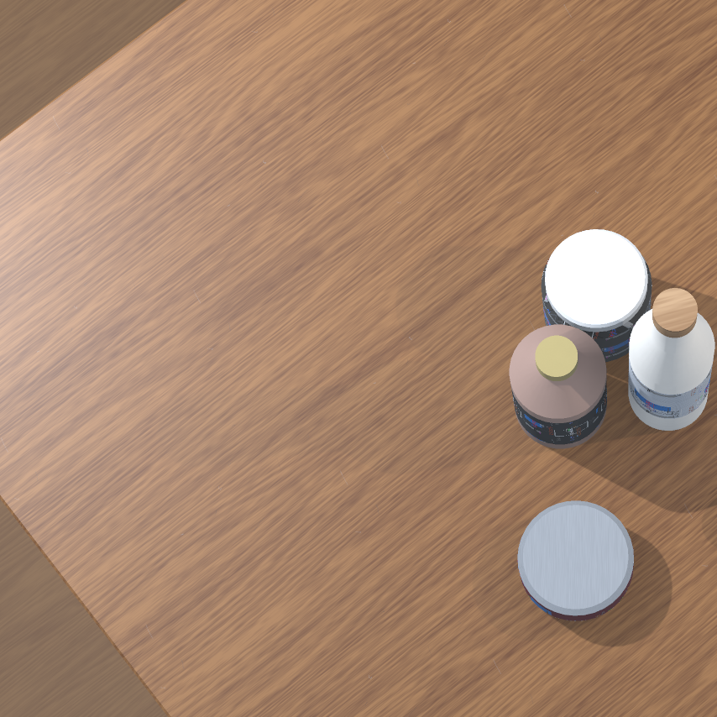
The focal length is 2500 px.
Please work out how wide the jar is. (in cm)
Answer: About 8 centimeters.
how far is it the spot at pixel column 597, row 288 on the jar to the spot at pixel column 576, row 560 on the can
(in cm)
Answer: It's about 20 centimeters.
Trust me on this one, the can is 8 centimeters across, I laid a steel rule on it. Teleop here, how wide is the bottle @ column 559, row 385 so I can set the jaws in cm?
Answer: 6 centimeters
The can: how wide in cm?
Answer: Using the given value, 8 centimeters.
